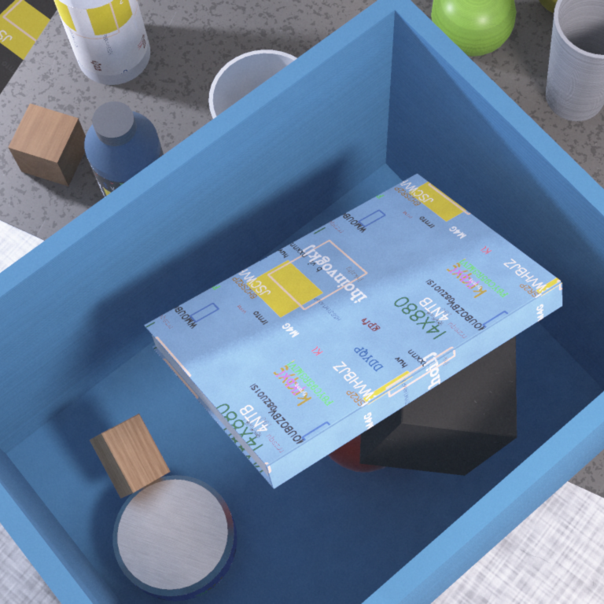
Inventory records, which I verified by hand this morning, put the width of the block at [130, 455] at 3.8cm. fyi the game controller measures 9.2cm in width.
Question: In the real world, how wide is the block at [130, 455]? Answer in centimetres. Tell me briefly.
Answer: 3.8cm

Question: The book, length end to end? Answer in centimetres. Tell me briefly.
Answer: 21.8cm.

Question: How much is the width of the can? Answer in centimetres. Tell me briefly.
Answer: 8.4cm

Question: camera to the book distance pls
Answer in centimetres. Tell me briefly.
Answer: It's 75.5cm away.

